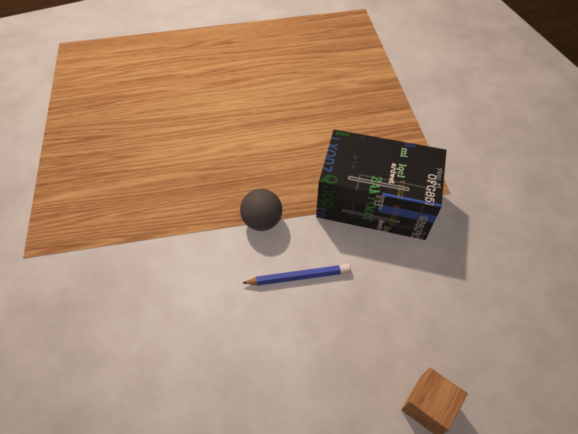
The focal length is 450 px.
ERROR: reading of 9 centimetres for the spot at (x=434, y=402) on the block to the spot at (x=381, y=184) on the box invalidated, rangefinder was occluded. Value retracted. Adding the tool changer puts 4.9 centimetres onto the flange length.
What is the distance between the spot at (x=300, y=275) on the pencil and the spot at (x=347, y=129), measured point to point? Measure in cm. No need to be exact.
Approximately 21 centimetres.

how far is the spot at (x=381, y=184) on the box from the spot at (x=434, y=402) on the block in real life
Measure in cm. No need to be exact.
Approximately 19 centimetres.

